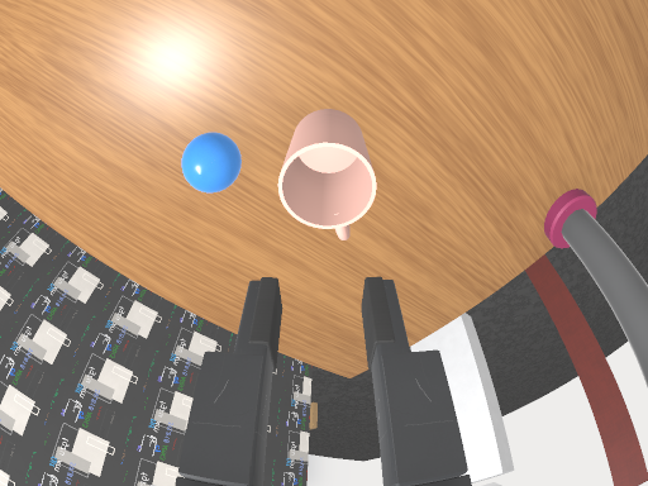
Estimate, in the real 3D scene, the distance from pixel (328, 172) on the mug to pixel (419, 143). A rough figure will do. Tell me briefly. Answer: Roughly 10 cm in a straight line.
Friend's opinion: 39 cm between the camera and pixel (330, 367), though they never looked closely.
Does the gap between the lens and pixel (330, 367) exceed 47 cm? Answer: yes
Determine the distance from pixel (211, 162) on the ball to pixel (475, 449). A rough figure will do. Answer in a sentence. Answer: The distance is about 154 cm.
